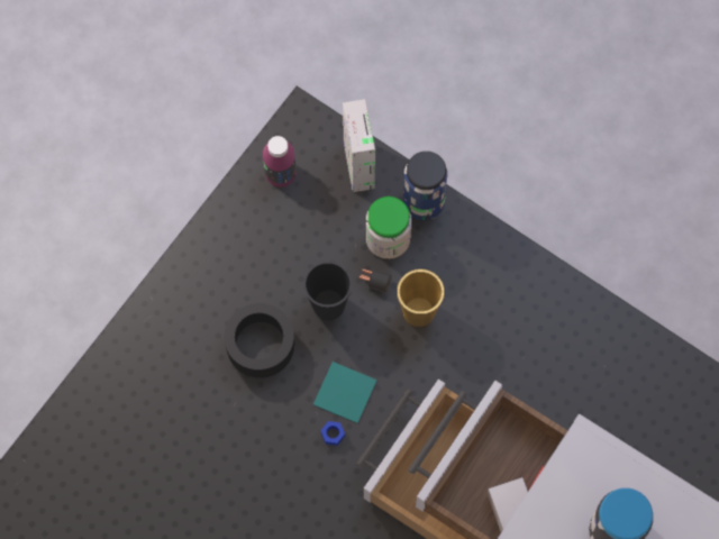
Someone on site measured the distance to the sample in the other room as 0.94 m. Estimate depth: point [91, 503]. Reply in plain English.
3.02 m or so.

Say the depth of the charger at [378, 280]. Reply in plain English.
3.11 m or so.

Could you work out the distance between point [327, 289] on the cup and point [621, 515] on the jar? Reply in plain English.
The distance is about 0.71 m.

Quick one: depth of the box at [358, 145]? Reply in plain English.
Depth: 3.04 m.

